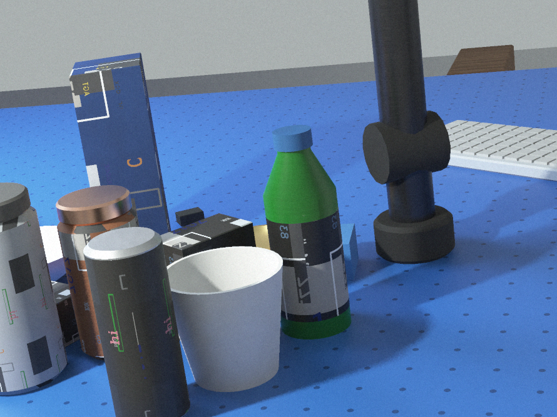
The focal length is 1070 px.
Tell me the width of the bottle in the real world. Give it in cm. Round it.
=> 6
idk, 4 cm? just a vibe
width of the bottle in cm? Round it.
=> 6
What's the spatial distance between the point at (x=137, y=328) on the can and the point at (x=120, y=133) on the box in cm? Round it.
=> 34
